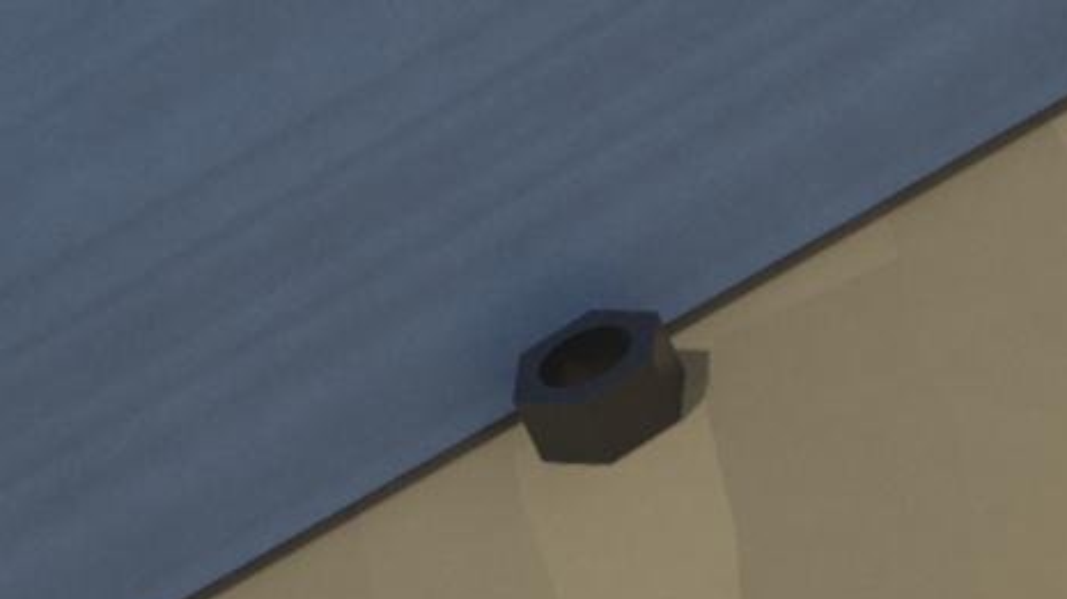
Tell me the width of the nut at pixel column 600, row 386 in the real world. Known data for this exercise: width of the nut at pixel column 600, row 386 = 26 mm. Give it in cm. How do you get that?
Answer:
True size = 2.6 cm, as given
So the width is 2.6 cm.
